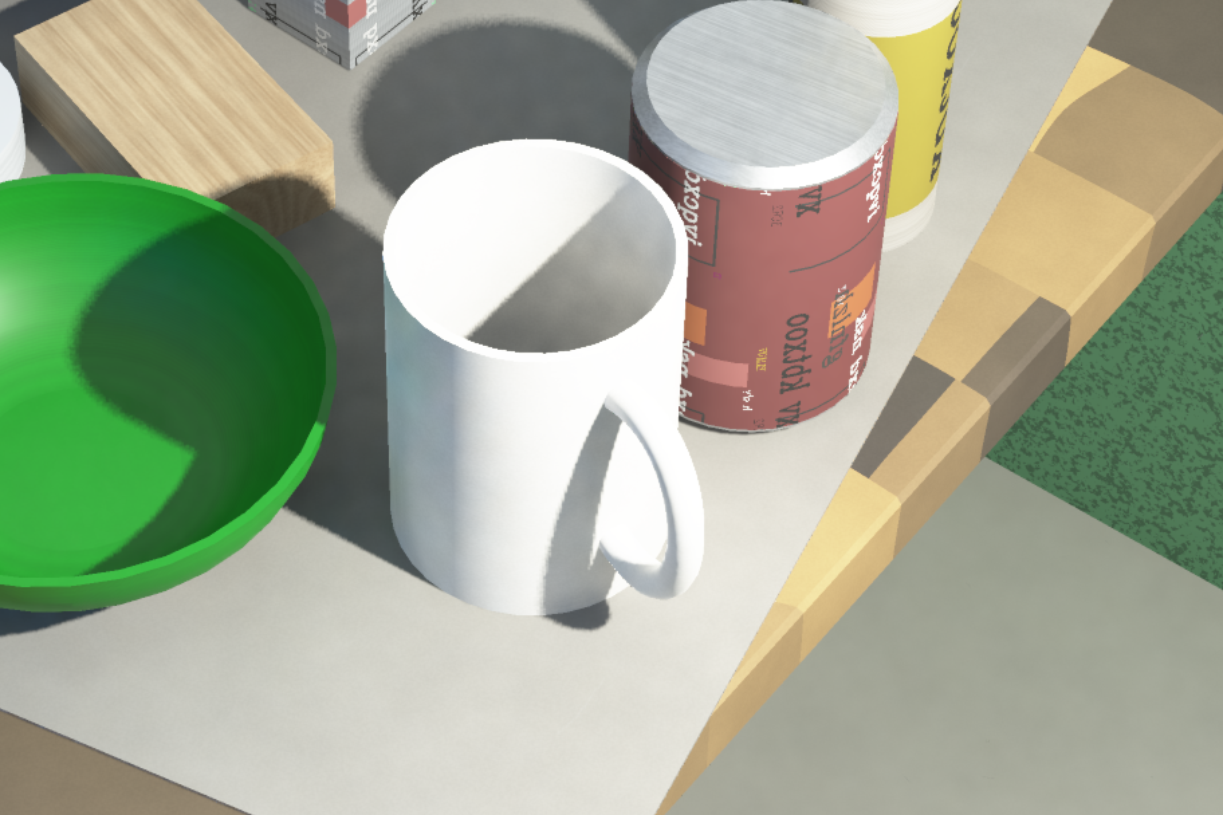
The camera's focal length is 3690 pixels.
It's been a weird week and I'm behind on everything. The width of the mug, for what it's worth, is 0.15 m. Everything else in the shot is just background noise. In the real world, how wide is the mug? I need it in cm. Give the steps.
True size ≈ 15.0 cm (from the question)
There's nothing to calculate: the width is 15.0 cm.
